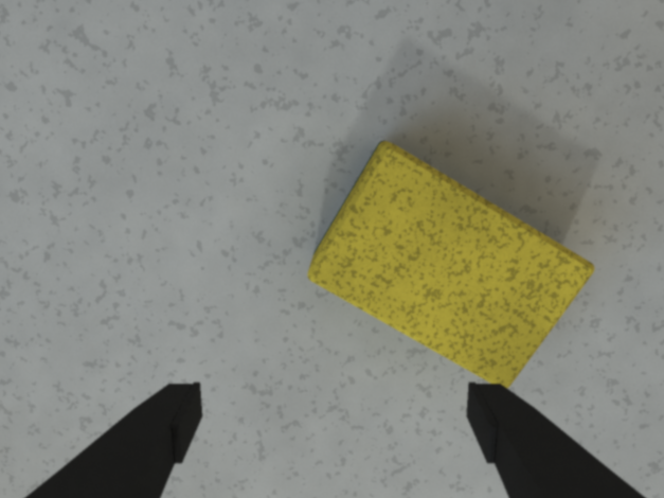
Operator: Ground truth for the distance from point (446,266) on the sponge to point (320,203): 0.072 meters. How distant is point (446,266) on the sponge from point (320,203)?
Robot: 0.072 meters
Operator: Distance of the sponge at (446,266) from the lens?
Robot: About 0.222 meters
